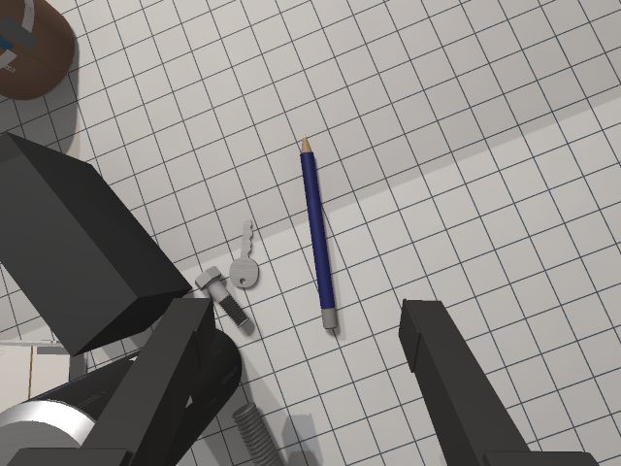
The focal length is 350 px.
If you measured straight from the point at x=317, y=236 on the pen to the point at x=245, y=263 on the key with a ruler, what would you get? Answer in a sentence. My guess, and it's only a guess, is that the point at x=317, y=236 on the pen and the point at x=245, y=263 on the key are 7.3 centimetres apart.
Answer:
The direct distance between the point at x=317, y=236 on the pen and the point at x=245, y=263 on the key works out to 5.2 centimetres.
